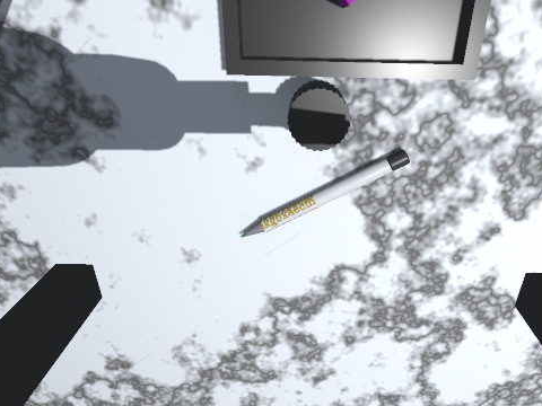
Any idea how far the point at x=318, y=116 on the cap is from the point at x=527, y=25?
I'd say 124 mm.

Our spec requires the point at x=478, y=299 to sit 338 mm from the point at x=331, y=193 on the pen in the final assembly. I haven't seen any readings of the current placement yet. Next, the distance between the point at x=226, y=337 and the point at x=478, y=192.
Roughly 215 mm.

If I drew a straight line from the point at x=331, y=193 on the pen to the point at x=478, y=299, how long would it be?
Roughly 144 mm in a straight line.

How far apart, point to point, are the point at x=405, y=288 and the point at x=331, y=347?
Approximately 80 mm.

